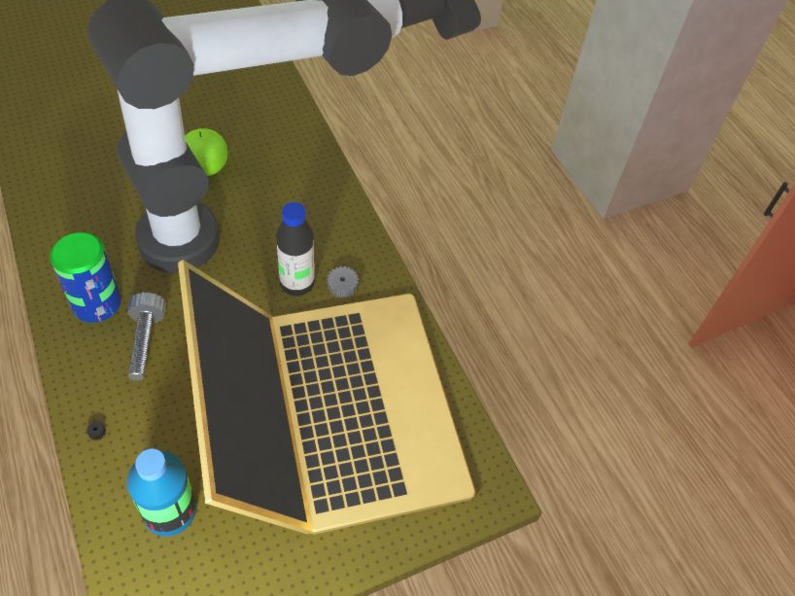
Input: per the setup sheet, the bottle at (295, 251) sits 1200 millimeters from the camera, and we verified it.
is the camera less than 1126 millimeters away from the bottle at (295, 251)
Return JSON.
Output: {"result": false}
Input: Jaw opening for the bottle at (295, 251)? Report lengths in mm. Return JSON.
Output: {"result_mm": 52}
